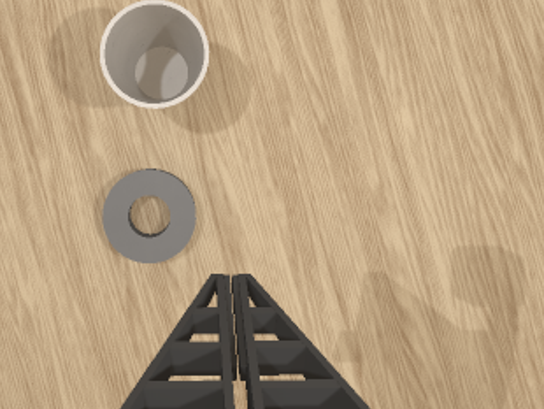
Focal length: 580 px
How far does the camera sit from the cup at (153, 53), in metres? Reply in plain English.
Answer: The z-distance from the camera to the cup at (153, 53) is 0.437 m.
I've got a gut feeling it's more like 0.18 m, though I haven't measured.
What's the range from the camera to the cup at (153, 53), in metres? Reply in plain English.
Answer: Measured from the camera, the cup at (153, 53) is 0.437 m away.
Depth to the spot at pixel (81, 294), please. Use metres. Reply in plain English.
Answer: The camera sees the spot at pixel (81, 294) at a depth of 0.452 m.
